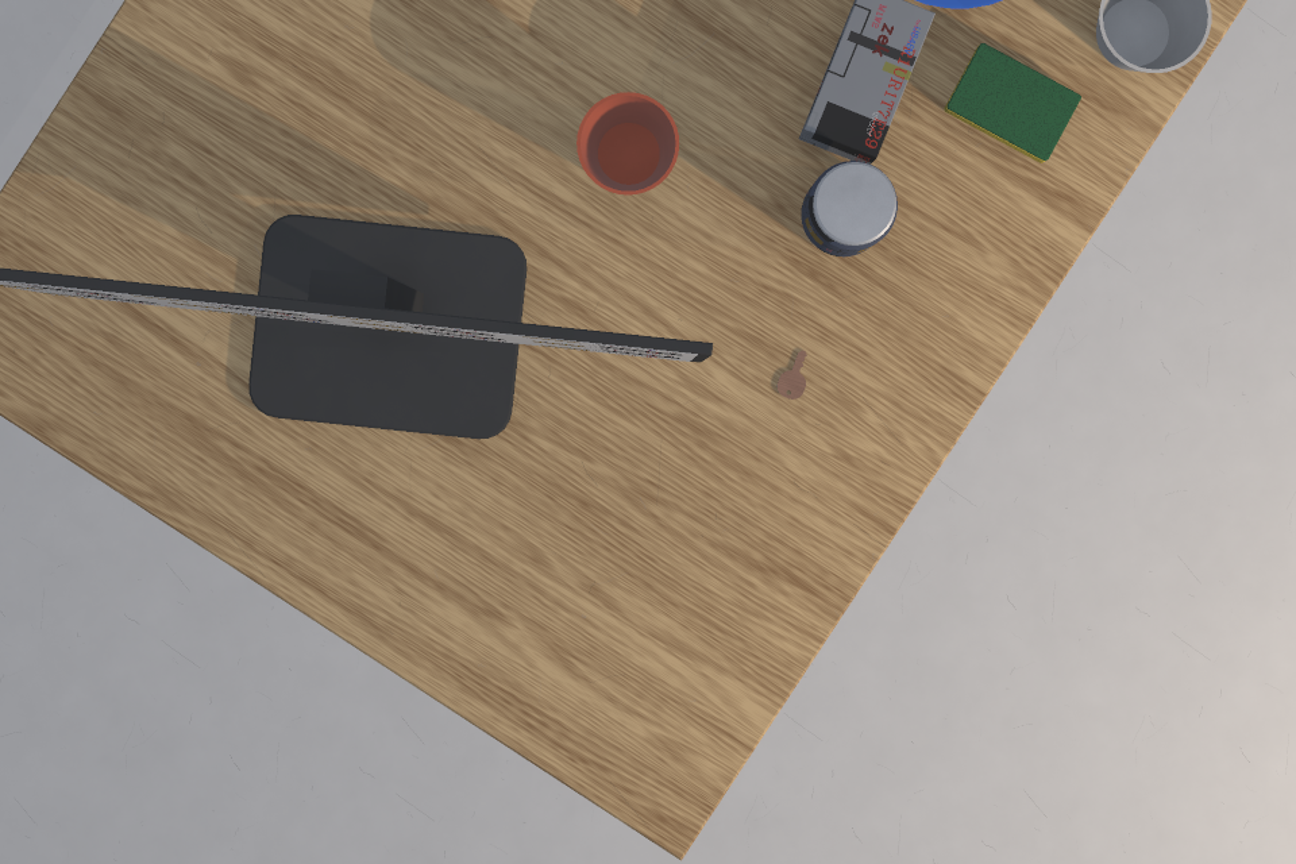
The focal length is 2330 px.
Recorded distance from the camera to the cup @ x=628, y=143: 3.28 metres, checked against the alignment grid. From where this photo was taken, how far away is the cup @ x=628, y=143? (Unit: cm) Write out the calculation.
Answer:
Distance from the camera = 328.0 cm (from the question)
There's nothing to calculate: the depth is 328.0 cm.
